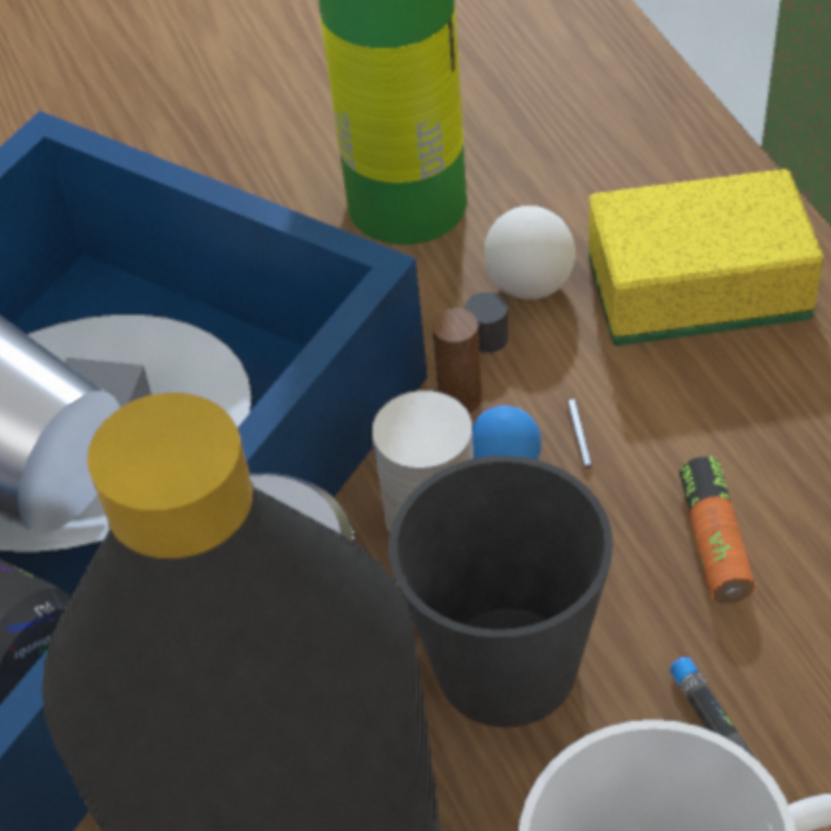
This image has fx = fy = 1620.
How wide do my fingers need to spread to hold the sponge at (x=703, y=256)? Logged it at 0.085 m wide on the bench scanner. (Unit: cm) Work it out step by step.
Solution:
Real size = 8.5 cm (your figure)
No estimate is needed, so the answer is 8.5 cm.
